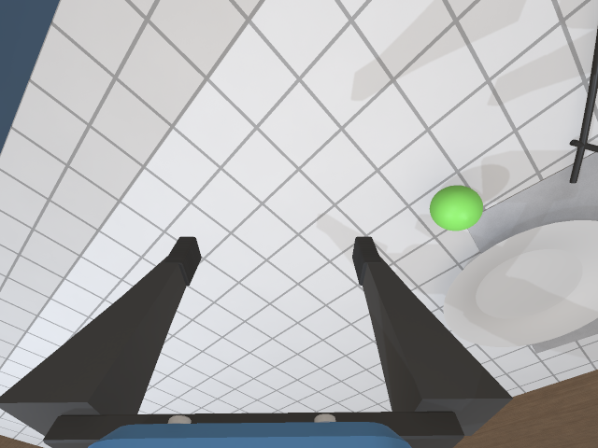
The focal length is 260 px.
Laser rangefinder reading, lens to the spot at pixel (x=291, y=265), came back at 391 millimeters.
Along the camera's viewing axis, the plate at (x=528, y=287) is 393 millimeters out.
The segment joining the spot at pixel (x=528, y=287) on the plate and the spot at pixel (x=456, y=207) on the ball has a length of 242 millimeters.
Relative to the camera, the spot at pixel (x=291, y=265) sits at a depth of 391 millimeters.
